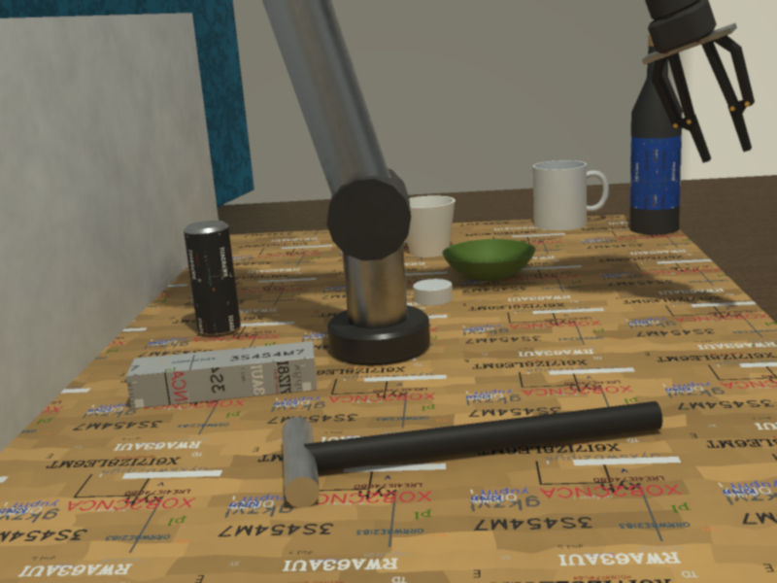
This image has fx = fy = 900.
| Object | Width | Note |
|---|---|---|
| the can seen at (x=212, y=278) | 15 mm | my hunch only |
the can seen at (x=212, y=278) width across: 51 mm.
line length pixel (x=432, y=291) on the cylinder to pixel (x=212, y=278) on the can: 276 mm.
